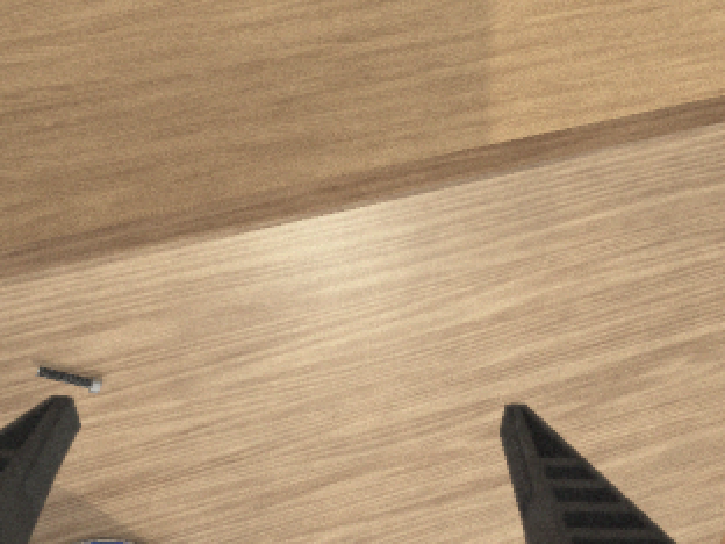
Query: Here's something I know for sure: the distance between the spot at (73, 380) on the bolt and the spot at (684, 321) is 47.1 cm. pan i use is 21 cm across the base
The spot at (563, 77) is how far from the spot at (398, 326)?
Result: 124.7 cm
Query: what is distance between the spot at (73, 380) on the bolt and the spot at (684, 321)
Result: From what you told me, 47.1 cm.
